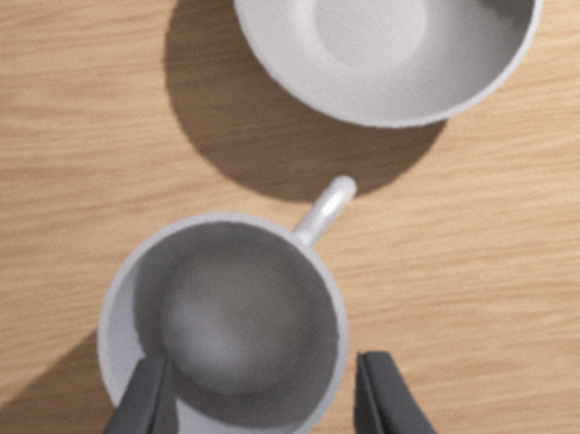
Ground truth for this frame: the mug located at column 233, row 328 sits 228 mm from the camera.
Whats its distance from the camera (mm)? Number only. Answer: 228
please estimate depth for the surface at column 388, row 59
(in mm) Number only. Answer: 245
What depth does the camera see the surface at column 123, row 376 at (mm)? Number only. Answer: 153
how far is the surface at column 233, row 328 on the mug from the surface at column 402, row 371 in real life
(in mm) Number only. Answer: 71
